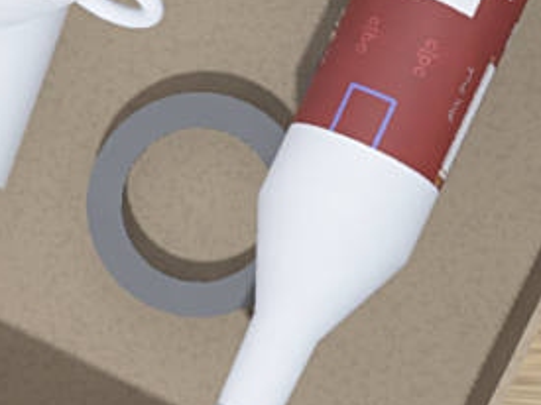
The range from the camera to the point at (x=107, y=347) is 2.44 m.
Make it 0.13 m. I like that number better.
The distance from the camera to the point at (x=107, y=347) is 2.44 m.
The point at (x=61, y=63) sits 2.44 m from the camera.
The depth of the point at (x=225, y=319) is 2.44 m.
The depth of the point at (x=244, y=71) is 2.44 m.
